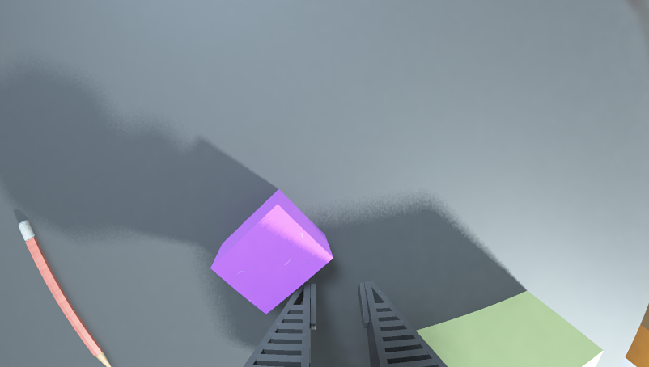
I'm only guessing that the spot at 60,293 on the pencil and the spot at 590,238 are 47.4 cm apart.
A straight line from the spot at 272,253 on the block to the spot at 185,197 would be 5.3 cm long.
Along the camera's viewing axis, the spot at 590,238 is 18 cm out.
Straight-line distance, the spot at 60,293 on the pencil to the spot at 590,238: 39.4 cm.
